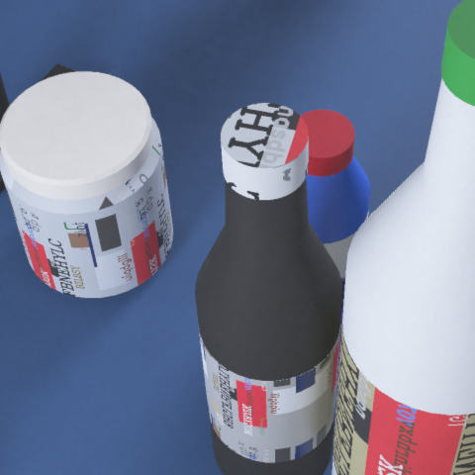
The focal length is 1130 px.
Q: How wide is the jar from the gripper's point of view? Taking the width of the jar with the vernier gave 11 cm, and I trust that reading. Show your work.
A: Actual span = 11.0 cm (as stated)
There's nothing to calculate: the width is 11.0 cm.
